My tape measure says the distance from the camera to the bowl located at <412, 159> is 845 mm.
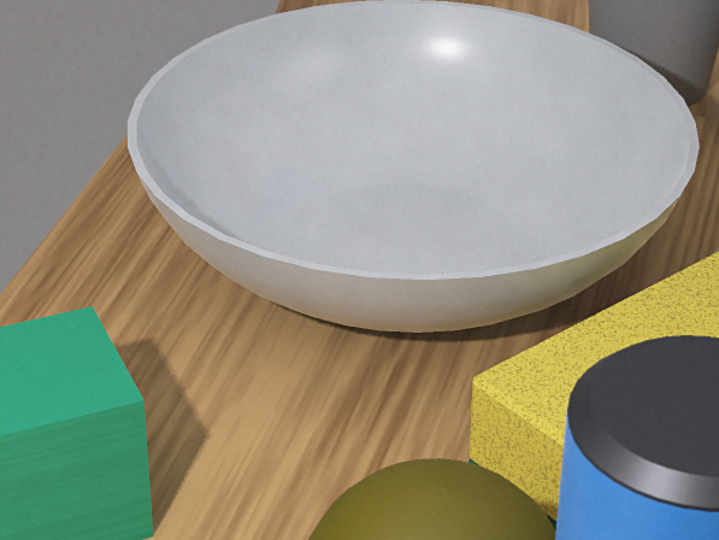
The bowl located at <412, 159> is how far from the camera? 845 mm.
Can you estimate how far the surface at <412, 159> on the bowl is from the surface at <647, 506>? 438 mm.
